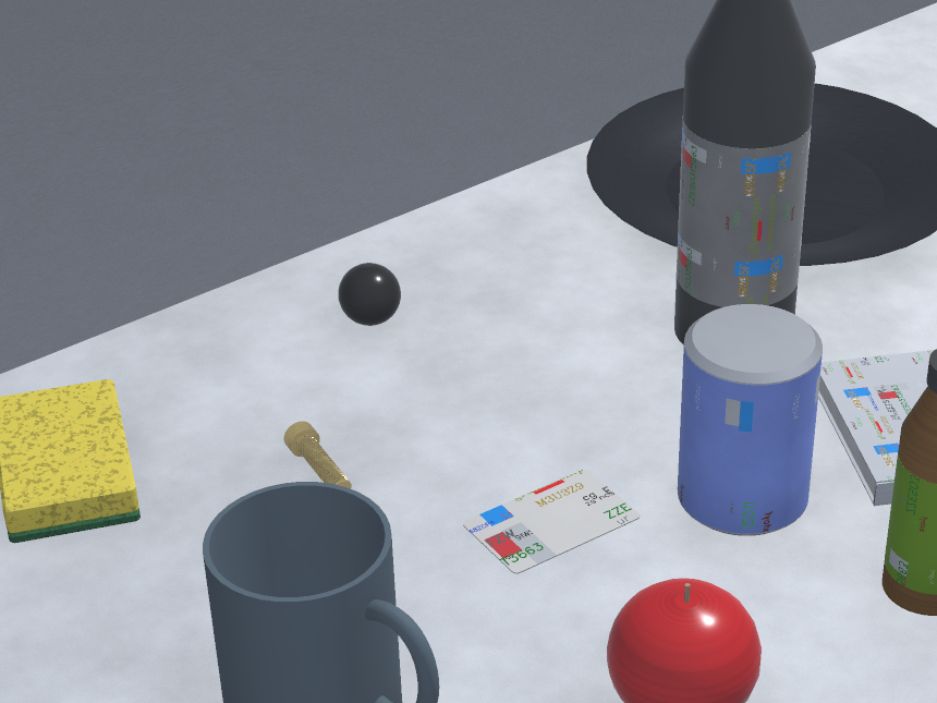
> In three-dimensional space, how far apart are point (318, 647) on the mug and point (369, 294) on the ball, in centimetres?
38 cm
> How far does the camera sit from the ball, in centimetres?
124.6 cm
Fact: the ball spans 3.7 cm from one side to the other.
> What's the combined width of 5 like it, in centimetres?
18.5 cm
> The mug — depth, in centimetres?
87 cm
